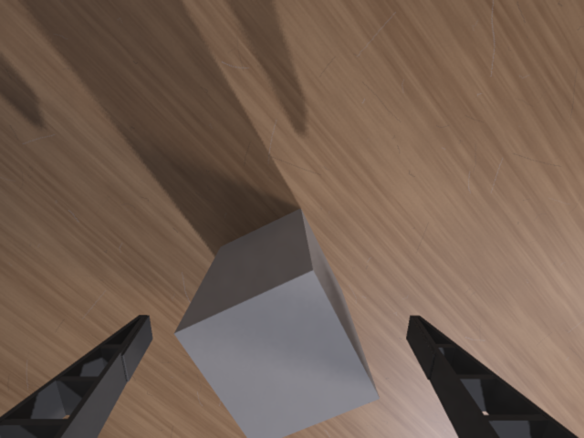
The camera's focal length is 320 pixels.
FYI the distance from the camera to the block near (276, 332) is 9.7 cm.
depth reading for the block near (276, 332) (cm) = 9.7
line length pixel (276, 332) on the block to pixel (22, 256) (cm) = 15.3
